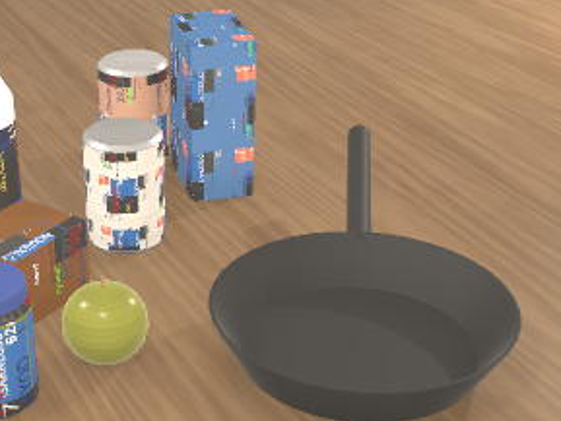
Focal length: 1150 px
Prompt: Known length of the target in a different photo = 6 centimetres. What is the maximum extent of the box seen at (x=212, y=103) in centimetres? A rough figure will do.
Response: close to 18 centimetres

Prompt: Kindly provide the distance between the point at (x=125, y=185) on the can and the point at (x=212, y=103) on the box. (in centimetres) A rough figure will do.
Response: About 14 centimetres, straight-line.

